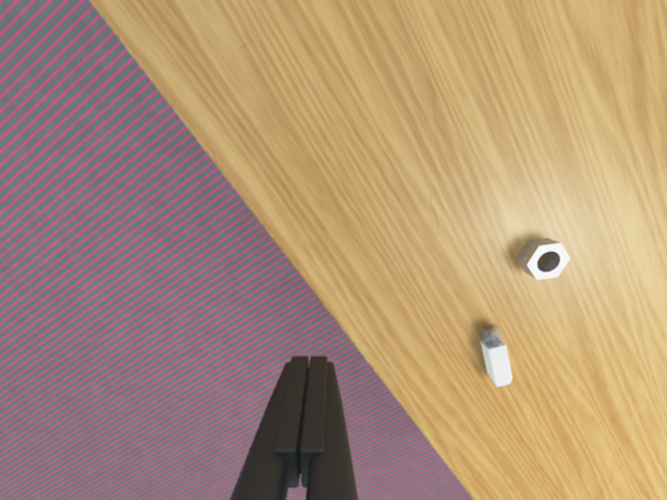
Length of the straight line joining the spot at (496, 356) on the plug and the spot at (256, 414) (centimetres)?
140
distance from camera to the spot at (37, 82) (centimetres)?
90
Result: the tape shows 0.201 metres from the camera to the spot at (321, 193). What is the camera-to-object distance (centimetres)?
20.1
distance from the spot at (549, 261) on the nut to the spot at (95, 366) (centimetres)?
165.4
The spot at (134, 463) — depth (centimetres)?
145.1
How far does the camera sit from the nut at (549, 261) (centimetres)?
21.4
